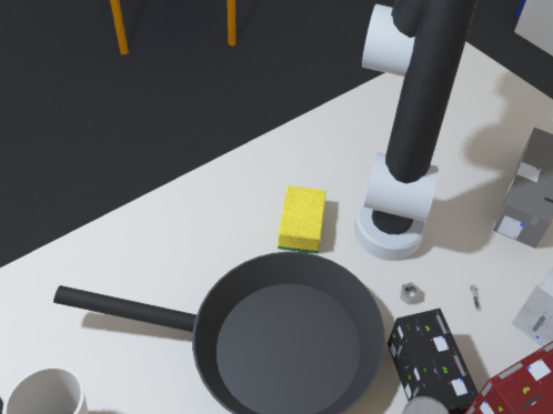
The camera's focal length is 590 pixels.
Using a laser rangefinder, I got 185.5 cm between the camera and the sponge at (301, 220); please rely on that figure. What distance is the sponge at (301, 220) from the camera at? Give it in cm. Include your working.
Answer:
Distance = 185.5 cm (from the question)
No estimate is needed, so the answer is 185.5 cm.
